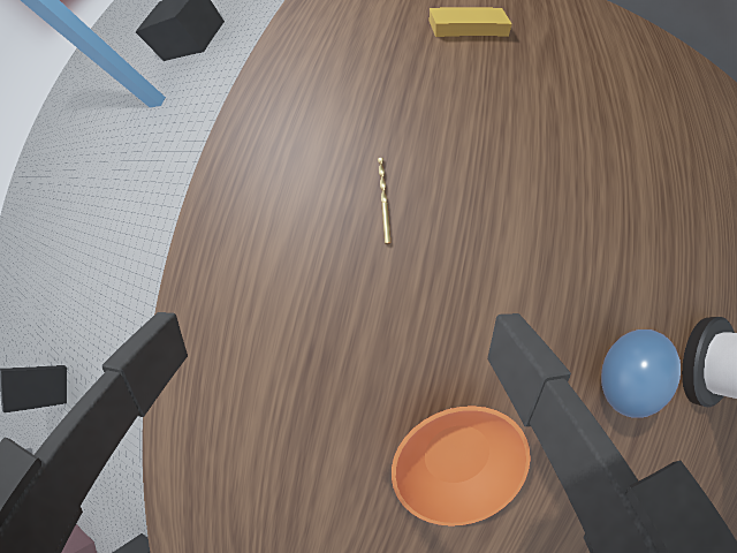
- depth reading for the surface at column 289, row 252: 0.246 m.
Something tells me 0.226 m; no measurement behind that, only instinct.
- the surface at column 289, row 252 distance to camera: 0.246 m.
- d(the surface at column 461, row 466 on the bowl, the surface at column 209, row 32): 2.285 m.
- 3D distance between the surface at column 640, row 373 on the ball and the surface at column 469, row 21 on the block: 0.345 m.
